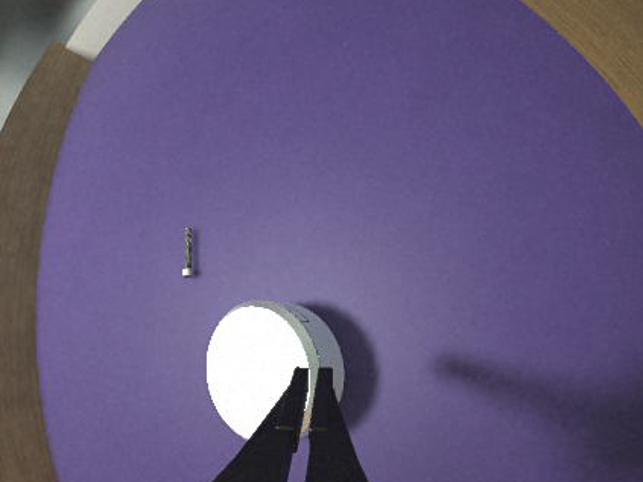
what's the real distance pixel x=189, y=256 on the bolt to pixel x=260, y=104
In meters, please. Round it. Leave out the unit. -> 0.15
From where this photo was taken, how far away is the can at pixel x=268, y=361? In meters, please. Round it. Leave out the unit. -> 0.16
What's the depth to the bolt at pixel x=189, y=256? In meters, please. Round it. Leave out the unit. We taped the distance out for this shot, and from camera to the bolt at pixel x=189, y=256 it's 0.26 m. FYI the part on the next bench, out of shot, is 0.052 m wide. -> 0.26
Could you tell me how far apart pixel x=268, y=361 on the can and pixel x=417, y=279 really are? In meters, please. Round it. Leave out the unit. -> 0.09
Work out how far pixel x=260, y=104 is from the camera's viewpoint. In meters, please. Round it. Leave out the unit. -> 0.27
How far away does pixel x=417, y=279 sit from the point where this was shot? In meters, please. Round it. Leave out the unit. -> 0.17
